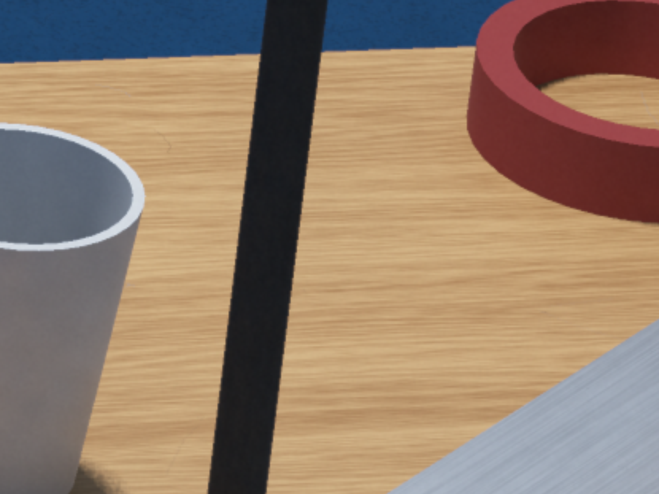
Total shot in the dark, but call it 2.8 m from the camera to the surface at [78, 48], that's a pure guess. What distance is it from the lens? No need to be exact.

Estimated at 3.5 m.

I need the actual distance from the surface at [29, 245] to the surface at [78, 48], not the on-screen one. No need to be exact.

approx 1.6 m

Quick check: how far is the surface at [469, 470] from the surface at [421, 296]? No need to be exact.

Roughly 0.1 m.

